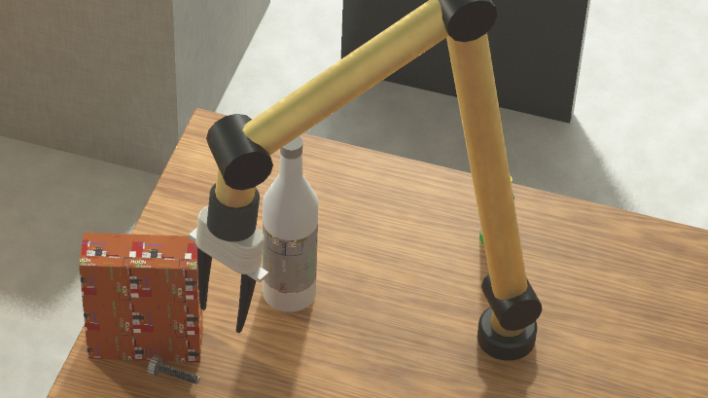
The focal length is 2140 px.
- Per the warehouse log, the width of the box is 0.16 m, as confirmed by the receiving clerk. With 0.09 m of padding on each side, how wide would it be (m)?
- 0.34 m.
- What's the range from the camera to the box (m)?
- ~2.93 m.
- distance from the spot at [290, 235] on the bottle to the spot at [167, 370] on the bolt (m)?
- ~0.26 m.
